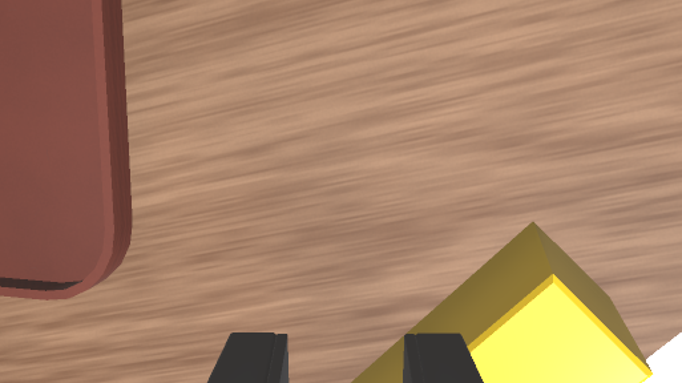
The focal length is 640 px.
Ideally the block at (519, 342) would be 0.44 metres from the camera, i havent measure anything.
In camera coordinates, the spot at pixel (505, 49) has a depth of 0.173 metres.
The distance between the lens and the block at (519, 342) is 0.139 metres.
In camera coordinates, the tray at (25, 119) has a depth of 0.203 metres.
